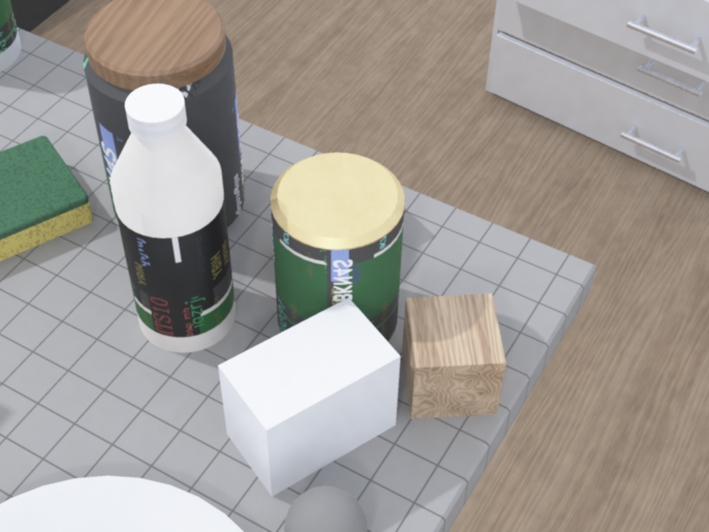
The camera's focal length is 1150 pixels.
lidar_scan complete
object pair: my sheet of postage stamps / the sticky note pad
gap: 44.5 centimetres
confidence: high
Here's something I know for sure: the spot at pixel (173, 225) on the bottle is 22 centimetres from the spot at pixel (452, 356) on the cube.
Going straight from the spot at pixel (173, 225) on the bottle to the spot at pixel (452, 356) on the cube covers 22 centimetres.
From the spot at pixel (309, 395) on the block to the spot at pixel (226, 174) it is 24.6 centimetres.
